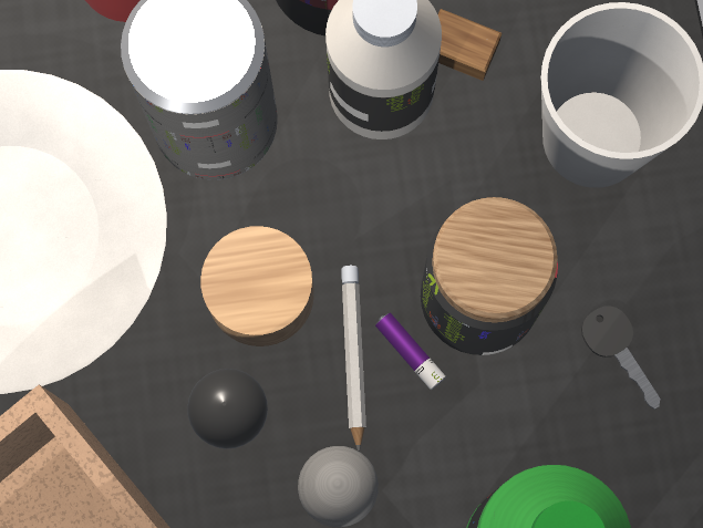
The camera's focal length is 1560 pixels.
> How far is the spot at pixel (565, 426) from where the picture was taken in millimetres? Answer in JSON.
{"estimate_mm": 796}
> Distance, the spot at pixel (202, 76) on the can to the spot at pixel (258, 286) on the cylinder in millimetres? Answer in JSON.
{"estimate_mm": 120}
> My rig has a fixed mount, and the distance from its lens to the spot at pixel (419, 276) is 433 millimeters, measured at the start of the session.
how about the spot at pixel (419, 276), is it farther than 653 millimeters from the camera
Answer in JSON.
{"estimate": false}
